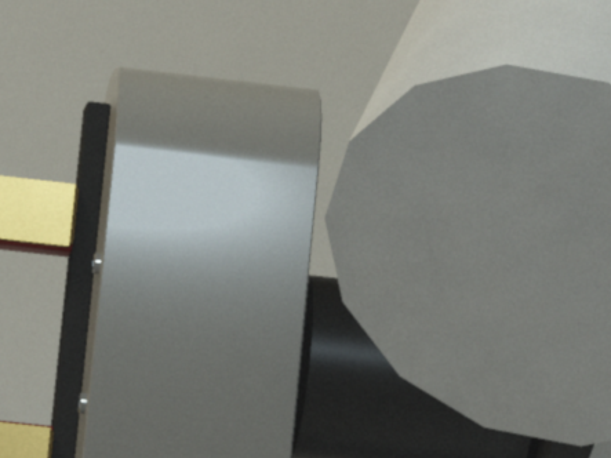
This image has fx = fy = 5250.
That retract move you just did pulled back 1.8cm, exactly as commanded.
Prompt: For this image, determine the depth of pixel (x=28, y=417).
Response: 148.1cm

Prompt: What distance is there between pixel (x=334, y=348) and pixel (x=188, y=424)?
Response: 4.2cm

